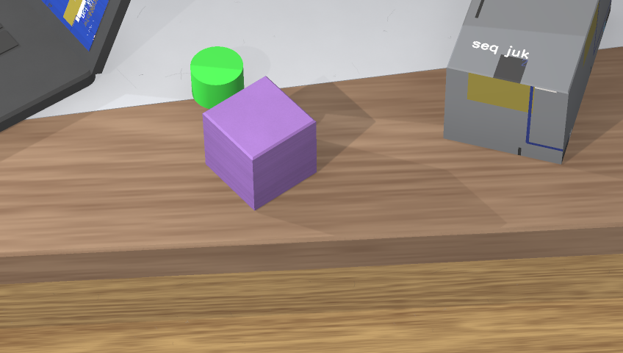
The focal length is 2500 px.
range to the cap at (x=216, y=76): 1.5 m
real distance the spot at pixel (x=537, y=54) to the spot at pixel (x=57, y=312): 0.9 m
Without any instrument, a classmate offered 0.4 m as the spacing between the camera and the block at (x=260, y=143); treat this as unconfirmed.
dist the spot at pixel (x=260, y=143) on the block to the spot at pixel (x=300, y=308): 0.8 m
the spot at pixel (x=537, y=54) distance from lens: 1.5 m
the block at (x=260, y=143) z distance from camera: 1.4 m
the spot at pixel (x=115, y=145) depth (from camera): 1.5 m
